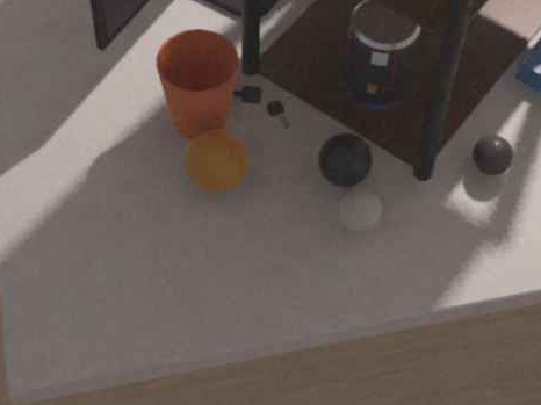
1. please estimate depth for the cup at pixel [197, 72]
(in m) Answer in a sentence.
I'd say 1.29 metres.
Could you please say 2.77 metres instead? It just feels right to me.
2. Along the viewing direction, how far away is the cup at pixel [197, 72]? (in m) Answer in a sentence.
The camera is 1.29 metres from the cup at pixel [197, 72].
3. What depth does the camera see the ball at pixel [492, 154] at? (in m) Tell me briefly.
Roughly 1.25 metres.
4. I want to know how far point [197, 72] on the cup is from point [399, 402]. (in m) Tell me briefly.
Roughly 0.94 metres in a straight line.
